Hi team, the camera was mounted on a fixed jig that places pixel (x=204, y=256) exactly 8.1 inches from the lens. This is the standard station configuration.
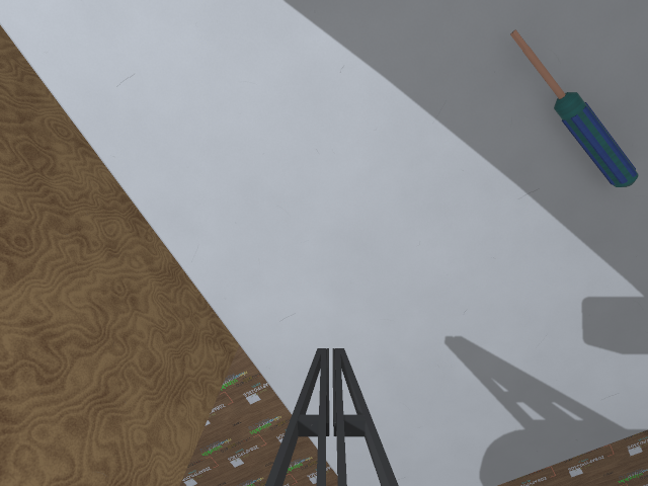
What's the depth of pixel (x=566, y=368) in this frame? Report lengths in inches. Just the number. 8.9
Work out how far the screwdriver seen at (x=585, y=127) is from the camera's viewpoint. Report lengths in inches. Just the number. 6.7
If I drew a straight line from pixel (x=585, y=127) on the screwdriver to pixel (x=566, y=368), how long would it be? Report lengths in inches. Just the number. 6
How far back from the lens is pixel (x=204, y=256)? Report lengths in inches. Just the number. 8.1
